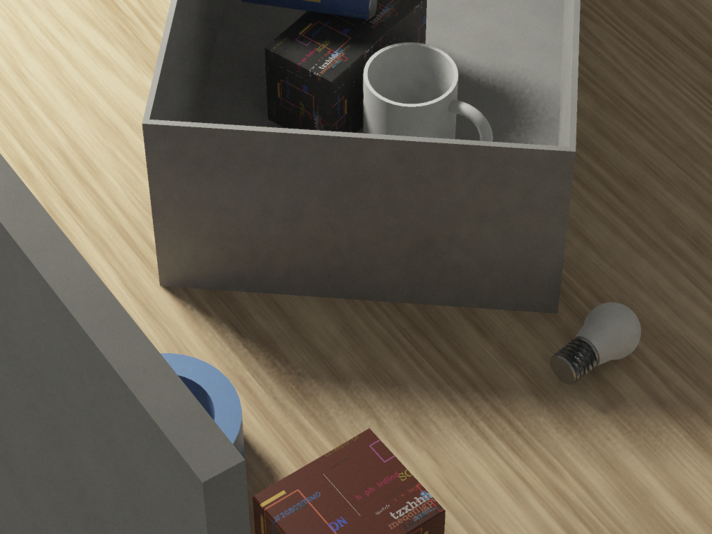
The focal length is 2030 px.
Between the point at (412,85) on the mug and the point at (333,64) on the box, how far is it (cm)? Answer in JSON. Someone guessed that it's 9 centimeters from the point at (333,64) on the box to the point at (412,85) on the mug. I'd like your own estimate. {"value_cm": 7.7}
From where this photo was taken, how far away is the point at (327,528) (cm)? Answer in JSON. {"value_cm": 128.9}
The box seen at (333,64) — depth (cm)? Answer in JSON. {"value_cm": 158.1}
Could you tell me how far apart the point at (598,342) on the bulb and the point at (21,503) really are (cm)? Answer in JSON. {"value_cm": 49.1}
